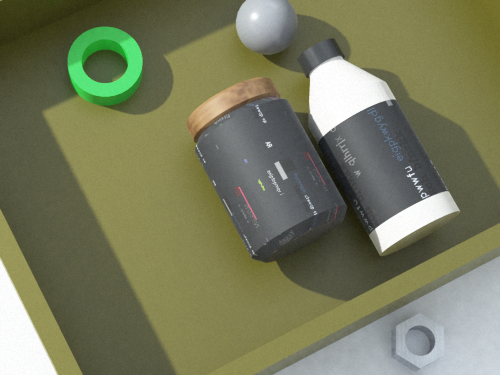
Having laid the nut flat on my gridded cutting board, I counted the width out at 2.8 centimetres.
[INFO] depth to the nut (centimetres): 65.2
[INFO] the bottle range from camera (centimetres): 63.7
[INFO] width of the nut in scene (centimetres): 2.8
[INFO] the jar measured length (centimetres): 8.5
